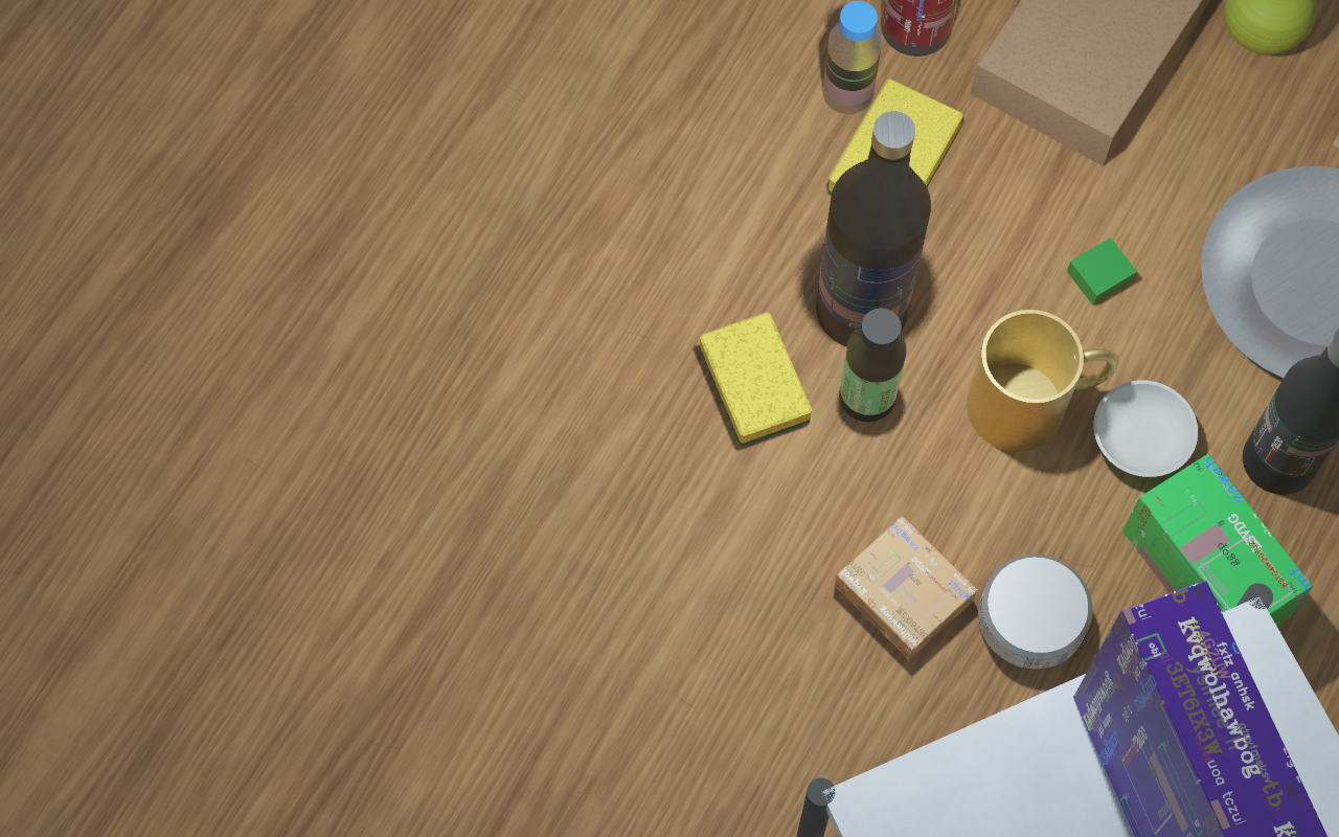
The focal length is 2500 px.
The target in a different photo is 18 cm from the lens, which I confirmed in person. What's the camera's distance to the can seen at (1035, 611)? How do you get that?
True span ≈ 8.4 cm
Edge pixels: (983, 591), (1086, 632)
Apparent span = √((1086 − 983)² + (632 − 591)²) = 111 px
Depth = focal length × true span ÷ apparent span = 2500 × 8.4 ÷ 111 = 189.2 cm
